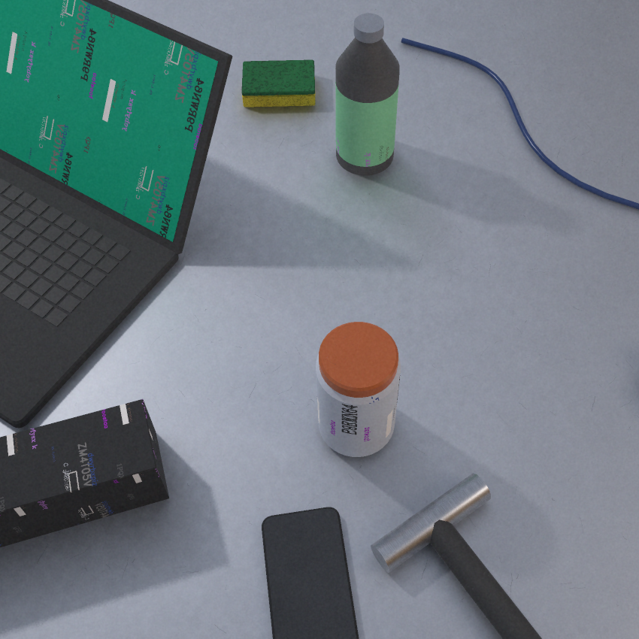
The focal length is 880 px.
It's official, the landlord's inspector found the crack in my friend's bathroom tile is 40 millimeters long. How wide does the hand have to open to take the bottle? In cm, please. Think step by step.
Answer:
Distance ≈ 92.4 cm
Opposite edges: (335, 94), (398, 94)
Size in the image = 398 − 335 = 63 px
True size = distance × size in the image / focal length = 92.4 × 63 / 880 = 6.6 cm
